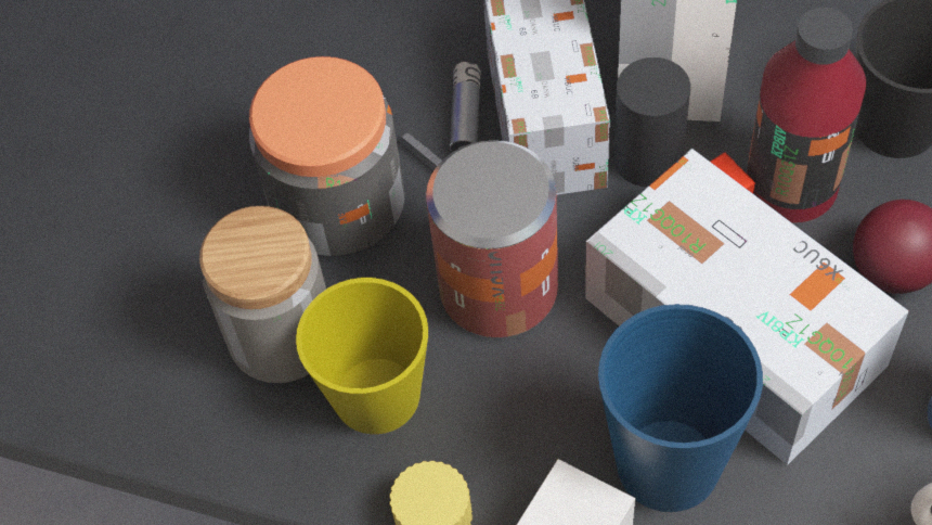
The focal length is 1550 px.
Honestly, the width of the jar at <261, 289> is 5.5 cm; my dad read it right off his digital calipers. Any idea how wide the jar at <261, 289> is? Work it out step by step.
Real size ≈ 5.5 cm (from the question)
No estimate is needed, so the answer is 5.5 cm.
